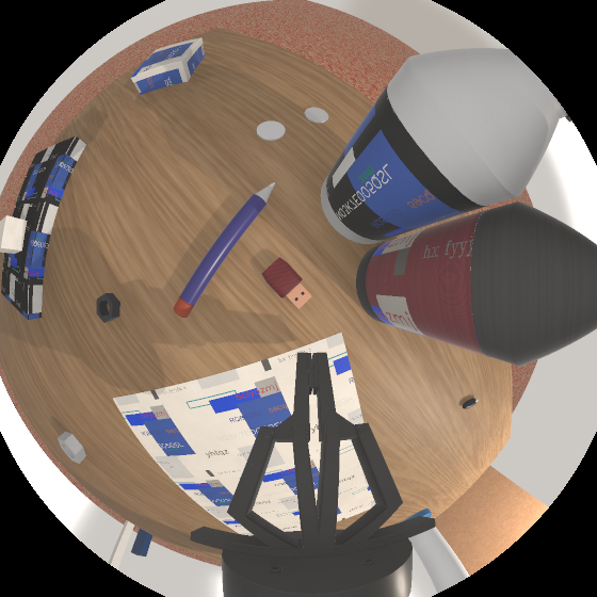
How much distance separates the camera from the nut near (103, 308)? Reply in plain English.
The camera sees the nut near (103, 308) at a depth of 106 mm.
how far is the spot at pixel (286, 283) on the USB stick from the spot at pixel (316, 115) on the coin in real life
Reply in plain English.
Taking depth into account, the spot at pixel (316, 115) on the coin and the spot at pixel (286, 283) on the USB stick are 150 mm apart.
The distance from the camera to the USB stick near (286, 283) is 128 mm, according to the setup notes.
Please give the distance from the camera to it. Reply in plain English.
The camera is separated from the USB stick near (286, 283) by 128 mm.
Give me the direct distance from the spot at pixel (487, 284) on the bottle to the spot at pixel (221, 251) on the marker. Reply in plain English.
The direct distance between the spot at pixel (487, 284) on the bottle and the spot at pixel (221, 251) on the marker works out to 132 mm.
